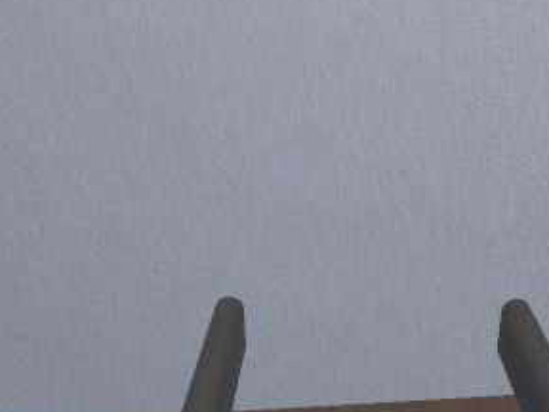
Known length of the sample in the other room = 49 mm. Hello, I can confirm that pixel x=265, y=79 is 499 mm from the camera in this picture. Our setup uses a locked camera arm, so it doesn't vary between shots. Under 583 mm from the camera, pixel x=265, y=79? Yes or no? yes
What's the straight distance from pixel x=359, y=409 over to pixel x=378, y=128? about 941 mm
